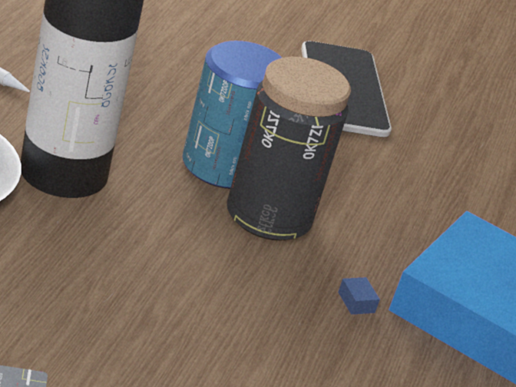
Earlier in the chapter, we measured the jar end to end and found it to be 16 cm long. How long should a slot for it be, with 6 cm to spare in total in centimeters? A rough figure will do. 22
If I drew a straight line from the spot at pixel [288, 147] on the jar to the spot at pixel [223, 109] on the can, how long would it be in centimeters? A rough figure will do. 9
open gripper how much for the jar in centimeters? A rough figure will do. 8
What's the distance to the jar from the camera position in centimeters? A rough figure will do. 110
